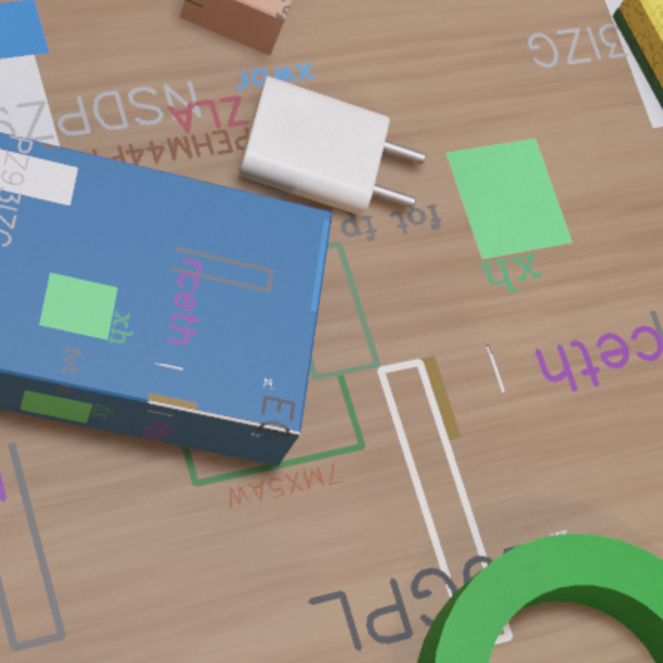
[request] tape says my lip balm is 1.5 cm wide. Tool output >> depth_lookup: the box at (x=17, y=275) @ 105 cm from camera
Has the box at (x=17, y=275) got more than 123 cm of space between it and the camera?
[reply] no
